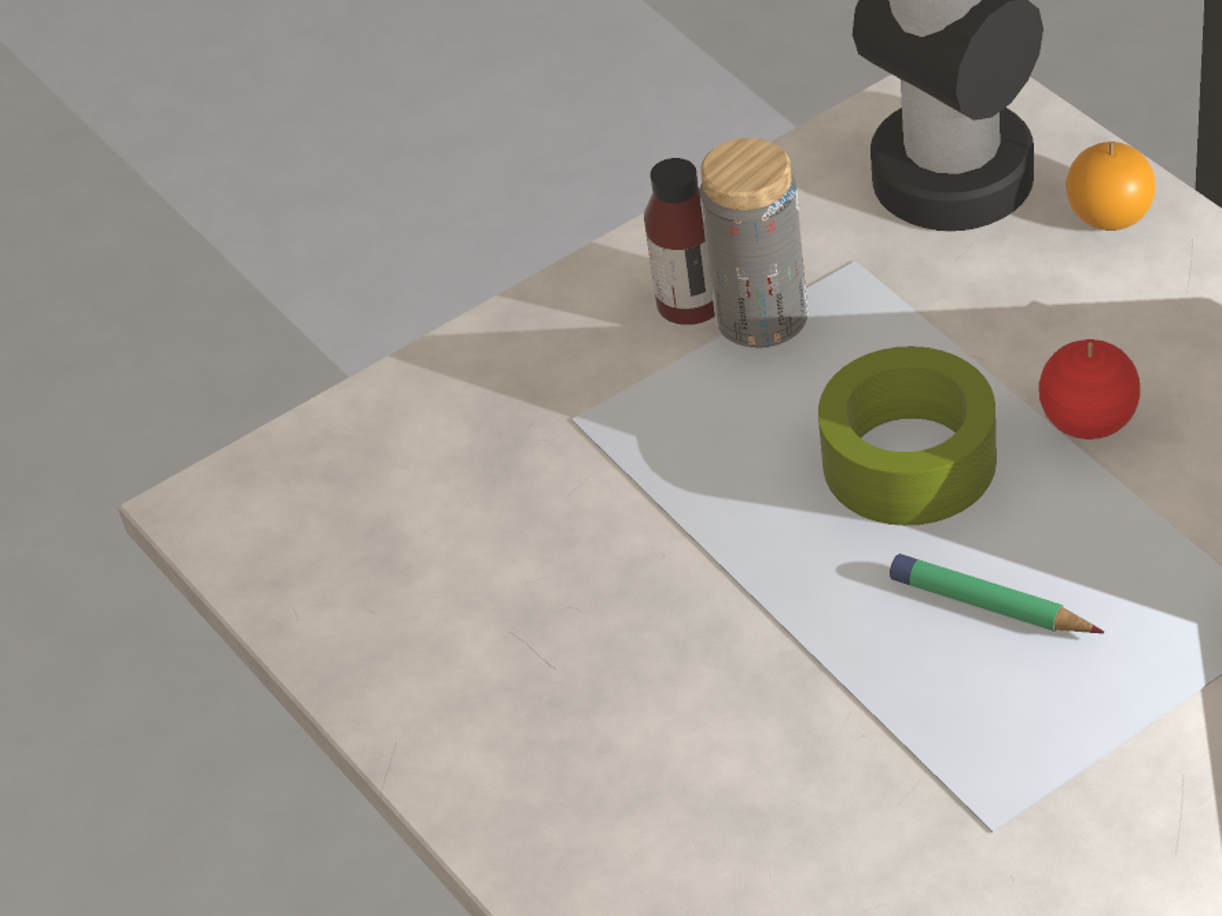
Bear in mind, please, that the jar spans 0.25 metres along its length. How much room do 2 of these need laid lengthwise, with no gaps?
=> Going by the figure you gave, it's 0.5 metres.
